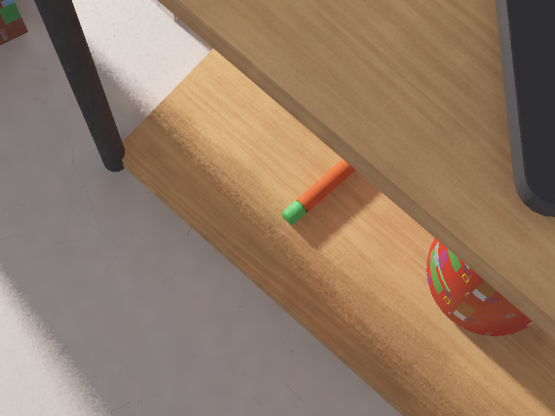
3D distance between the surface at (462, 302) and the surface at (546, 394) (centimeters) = 8
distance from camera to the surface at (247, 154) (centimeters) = 67.3
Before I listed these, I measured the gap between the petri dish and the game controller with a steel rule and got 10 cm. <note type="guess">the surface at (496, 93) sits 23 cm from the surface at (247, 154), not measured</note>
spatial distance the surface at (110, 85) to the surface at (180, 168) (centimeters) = 6.6
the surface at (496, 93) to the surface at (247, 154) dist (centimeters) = 33.5
